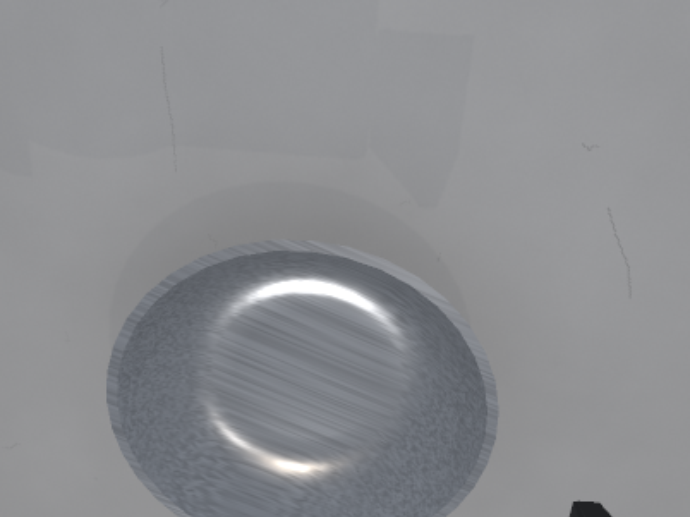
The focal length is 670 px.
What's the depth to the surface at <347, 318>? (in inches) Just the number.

7.6

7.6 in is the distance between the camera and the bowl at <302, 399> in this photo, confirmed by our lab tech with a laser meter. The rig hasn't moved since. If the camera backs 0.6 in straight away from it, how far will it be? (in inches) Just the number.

8.2

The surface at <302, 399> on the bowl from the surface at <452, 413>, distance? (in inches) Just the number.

1.7

